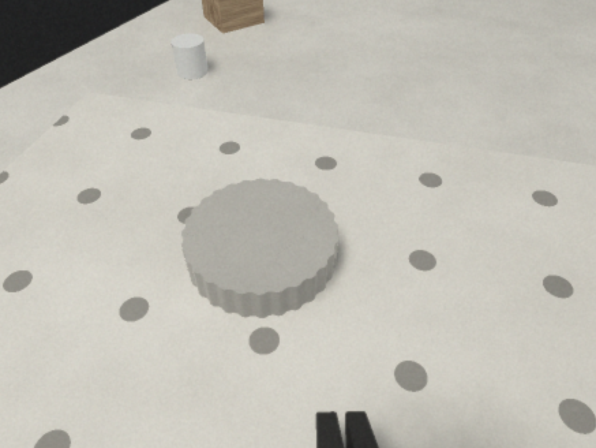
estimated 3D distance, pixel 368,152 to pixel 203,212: 9 centimeters.
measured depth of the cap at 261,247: 17 centimeters.
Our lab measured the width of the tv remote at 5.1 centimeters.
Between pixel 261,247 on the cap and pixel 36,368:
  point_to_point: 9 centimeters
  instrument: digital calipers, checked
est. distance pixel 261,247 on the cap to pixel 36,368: 9 centimeters.
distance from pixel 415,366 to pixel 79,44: 256 centimeters.
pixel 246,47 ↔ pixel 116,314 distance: 23 centimeters.
